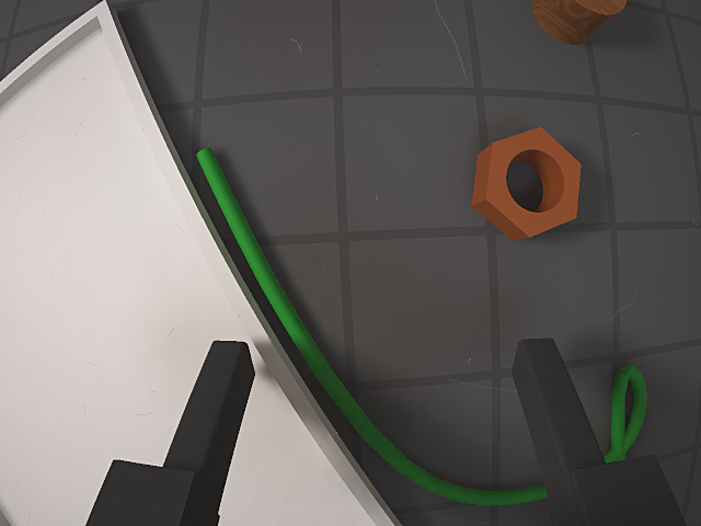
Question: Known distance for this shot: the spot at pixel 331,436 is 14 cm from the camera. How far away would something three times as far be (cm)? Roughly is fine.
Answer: 42

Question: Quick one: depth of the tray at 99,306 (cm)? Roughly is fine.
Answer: 15

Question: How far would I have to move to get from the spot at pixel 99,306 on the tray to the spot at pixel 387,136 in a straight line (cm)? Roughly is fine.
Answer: 12

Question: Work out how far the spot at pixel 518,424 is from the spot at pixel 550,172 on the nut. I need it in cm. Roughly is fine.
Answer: 9

